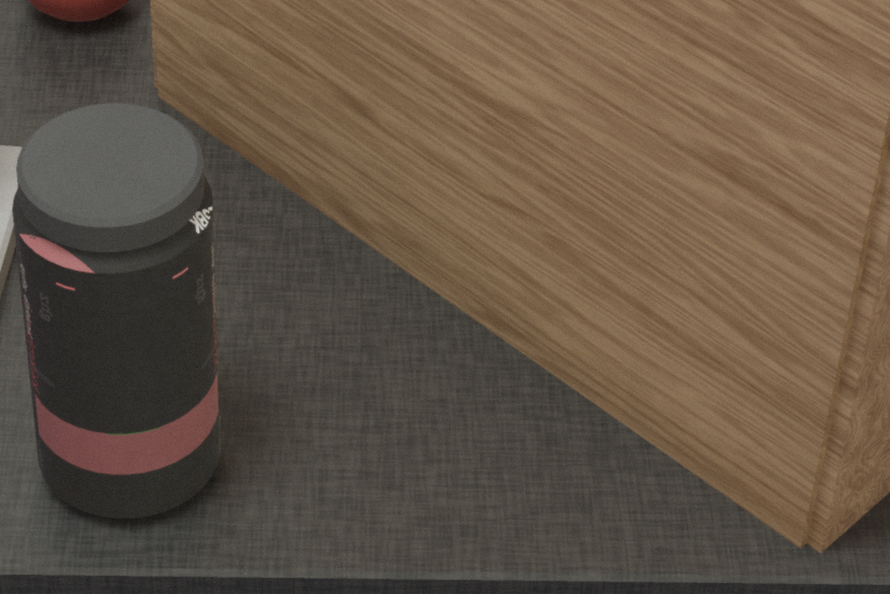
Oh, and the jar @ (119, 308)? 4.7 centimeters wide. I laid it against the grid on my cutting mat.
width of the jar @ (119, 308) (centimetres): 4.7
